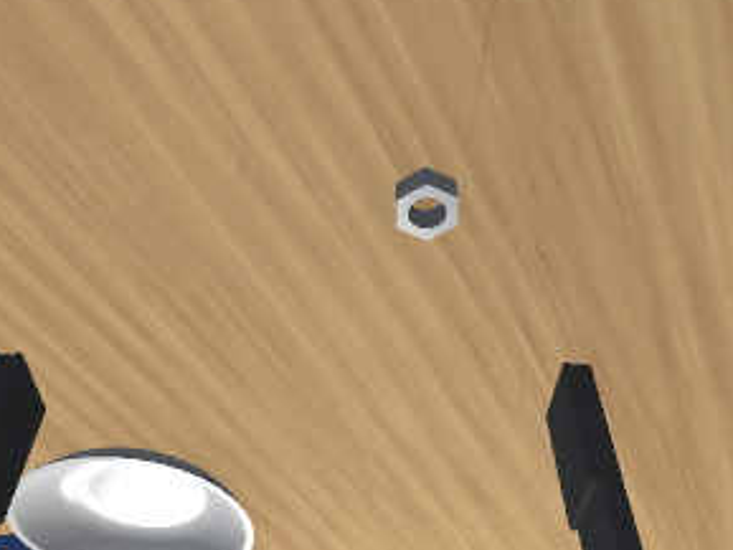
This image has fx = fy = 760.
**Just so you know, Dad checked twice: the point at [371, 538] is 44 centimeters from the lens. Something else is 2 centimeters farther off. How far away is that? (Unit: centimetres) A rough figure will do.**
46 centimeters

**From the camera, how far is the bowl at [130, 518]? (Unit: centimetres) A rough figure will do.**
42 centimeters

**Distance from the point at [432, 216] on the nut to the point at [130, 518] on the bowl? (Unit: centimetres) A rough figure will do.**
26 centimeters

